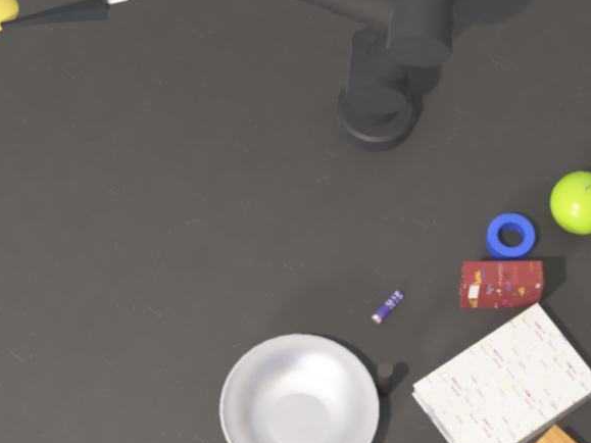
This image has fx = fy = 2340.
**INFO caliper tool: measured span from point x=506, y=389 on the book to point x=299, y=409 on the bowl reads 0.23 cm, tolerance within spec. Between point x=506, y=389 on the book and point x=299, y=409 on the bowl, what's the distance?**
About 0.23 metres, going by the photo. Is 0.23 cm a typo?

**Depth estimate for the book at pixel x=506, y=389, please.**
2.59 metres

